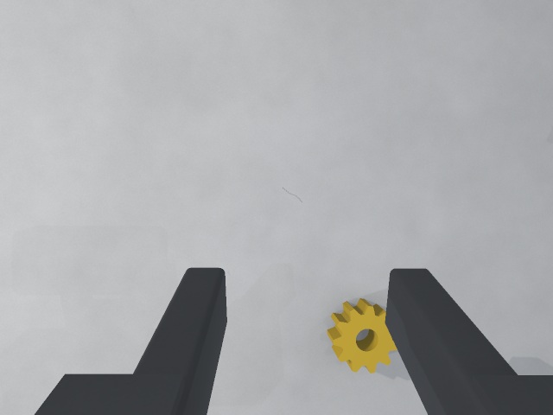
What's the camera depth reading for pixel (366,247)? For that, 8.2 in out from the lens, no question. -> The stated value is 8.2 in.
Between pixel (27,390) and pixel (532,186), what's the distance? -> 11.8 in
